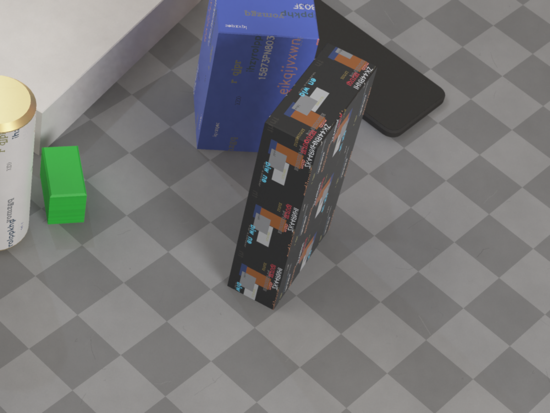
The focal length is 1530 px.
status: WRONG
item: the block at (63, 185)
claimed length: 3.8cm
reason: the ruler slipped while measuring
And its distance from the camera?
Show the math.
Physical span: about 5.7 cm
Edge pixels: (57, 147), (69, 222)
Apparent span = sqrt((69 - 57)^2 + (222 - 147)^2) = 76 px
Depth = focal length * physical span / apparent span = 1530 * 5.7 / 76 = 114.8 cm
